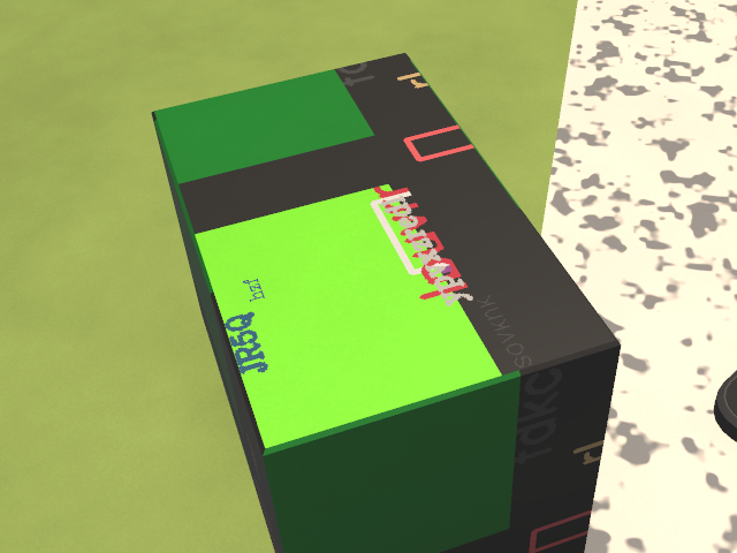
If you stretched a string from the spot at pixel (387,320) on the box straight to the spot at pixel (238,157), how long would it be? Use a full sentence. Taking depth into account, the spot at pixel (387,320) on the box and the spot at pixel (238,157) are 0.066 m apart.
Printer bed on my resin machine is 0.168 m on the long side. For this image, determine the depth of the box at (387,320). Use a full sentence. Relative to the camera, the box at (387,320) sits at a depth of 0.192 m.
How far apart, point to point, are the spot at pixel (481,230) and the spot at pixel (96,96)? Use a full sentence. Between the spot at pixel (481,230) and the spot at pixel (96,96), the distance is 0.243 m.
